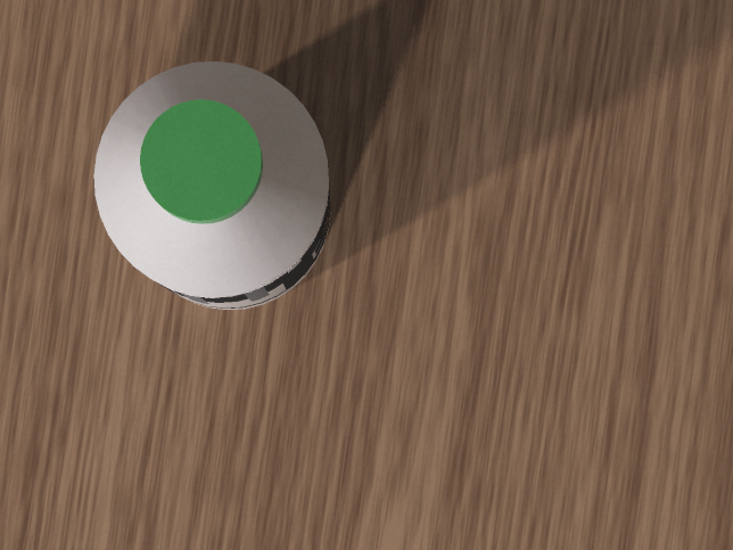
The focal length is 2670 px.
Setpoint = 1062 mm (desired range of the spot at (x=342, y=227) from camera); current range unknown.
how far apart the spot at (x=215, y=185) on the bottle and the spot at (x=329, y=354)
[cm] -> Approx. 18.9 cm
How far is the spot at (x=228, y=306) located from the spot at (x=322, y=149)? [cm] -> Approx. 10.8 cm
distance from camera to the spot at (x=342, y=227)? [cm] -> Approx. 84.2 cm
